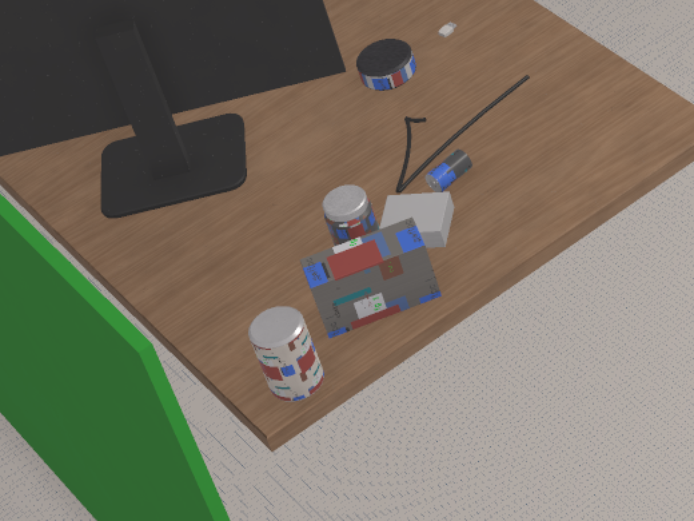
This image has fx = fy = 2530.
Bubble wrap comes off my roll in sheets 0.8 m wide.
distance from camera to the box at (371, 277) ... 3.32 m
